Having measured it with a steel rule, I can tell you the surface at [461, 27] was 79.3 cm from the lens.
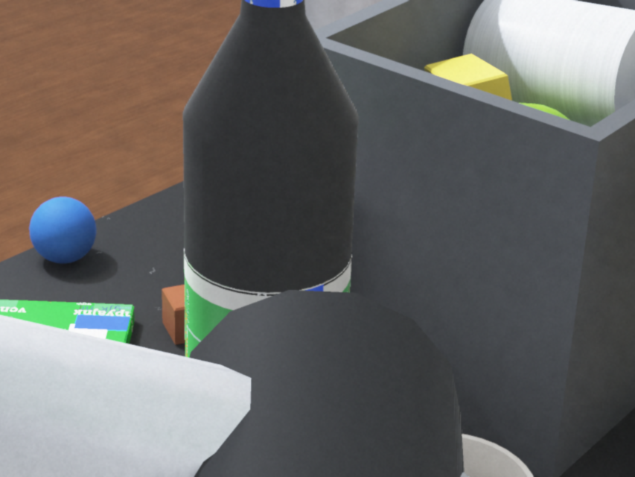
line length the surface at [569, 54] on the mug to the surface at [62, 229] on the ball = 28.6 cm.
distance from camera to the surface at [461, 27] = 79.3 cm.
